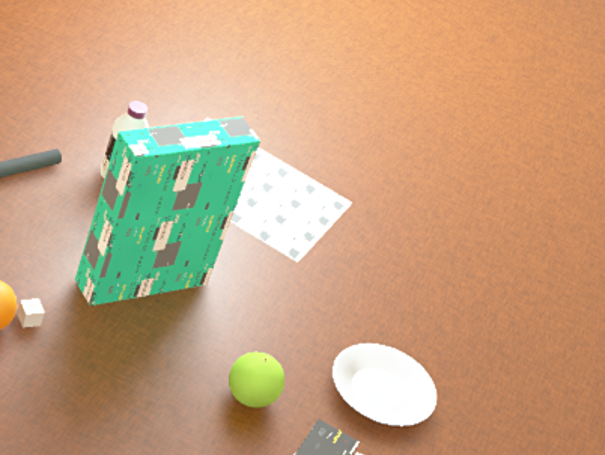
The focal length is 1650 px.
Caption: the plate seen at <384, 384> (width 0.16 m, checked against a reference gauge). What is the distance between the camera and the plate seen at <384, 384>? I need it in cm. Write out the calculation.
True size = 16.0 cm (given)
Edges: (335, 360), (432, 408)
Size in pixels = sqrt((432 - 335)**2 + (408 - 360)**2) = 108 px
Distance = focal length * true size / size in pixels = 1650 * 16.0 / 108 = 244.4 cm
